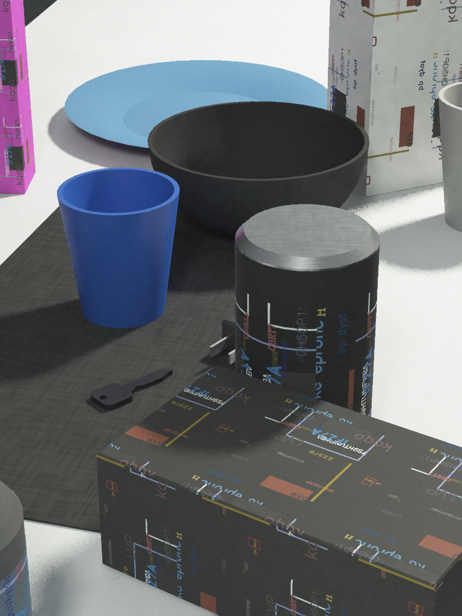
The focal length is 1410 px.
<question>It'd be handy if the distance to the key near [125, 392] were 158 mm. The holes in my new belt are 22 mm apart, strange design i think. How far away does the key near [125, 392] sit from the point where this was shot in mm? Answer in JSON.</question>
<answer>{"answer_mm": 744}</answer>
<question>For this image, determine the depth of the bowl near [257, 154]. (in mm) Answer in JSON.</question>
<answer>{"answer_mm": 984}</answer>
